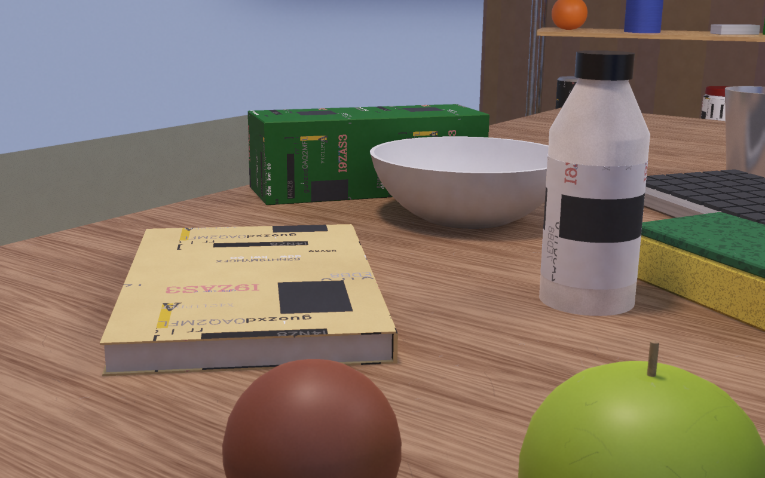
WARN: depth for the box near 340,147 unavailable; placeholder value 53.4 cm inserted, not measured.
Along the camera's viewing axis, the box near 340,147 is 73.5 cm out.
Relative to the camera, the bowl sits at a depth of 62.3 cm.
